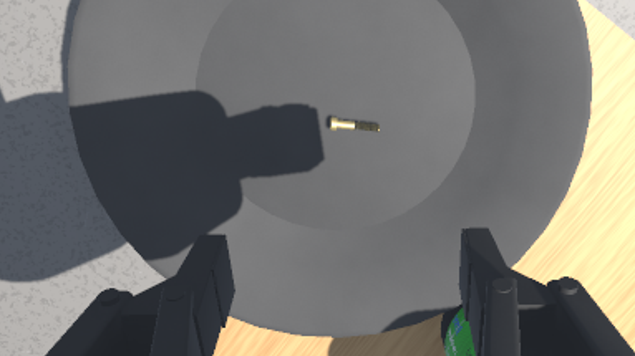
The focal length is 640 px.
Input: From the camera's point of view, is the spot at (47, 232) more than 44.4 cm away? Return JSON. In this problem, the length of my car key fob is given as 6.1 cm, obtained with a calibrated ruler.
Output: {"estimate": false}
